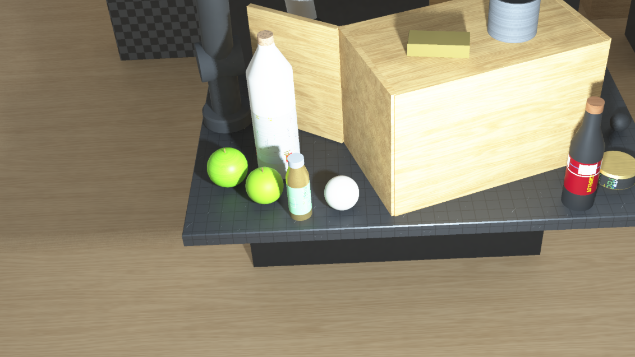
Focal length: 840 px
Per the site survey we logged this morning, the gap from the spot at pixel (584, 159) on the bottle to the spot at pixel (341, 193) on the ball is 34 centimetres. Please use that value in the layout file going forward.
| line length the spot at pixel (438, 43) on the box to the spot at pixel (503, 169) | 23 centimetres |
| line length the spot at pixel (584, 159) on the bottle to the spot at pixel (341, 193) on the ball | 34 centimetres |
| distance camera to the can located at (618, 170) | 123 centimetres |
